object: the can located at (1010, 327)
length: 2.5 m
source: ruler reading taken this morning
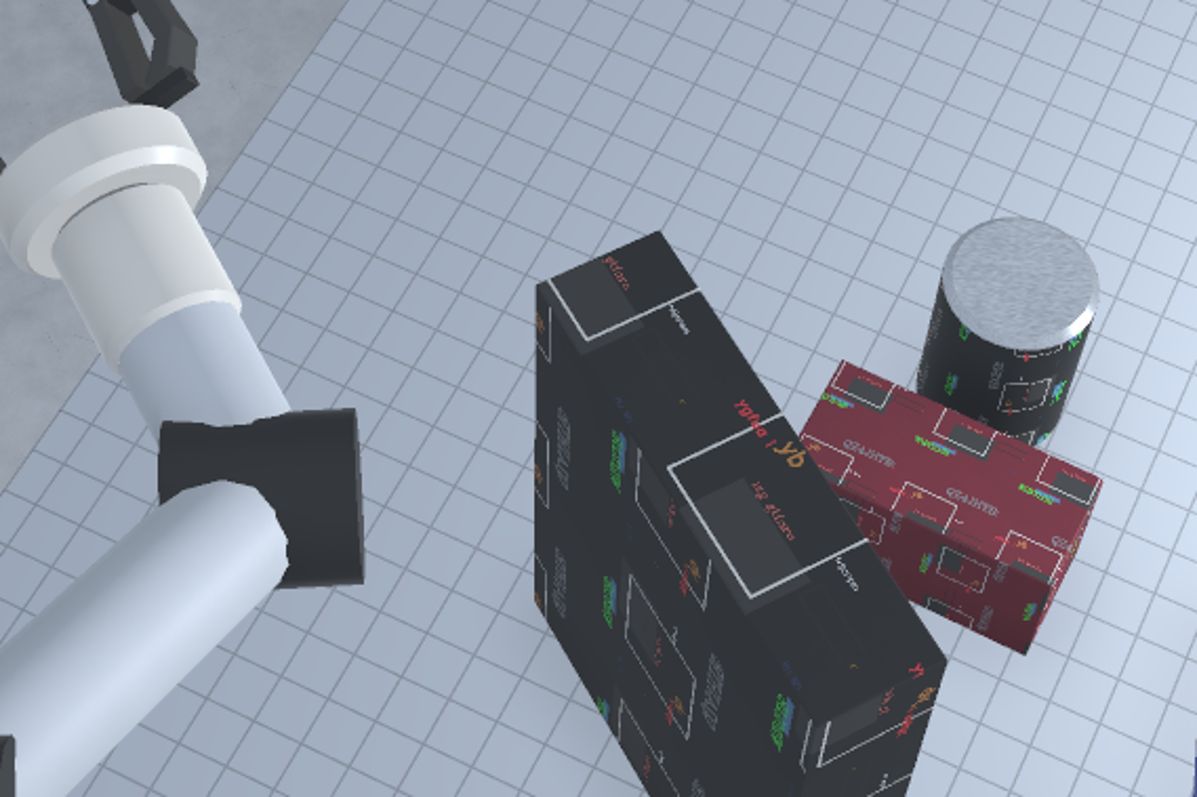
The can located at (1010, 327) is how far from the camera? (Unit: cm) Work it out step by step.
2.5 m can't be right, so I'll go by the picture.
Physical size ≈ 10.1 cm
Opposite edges: (976, 418), (1041, 221)
Size in the image = √((1041 − 976)² + (418 − 221)²) = 207 px
Focal length ≈ 2670 px
Depth = focal length × physical size ÷ size in the image = 2670 × 10.1 ÷ 207 = 130.3 cm
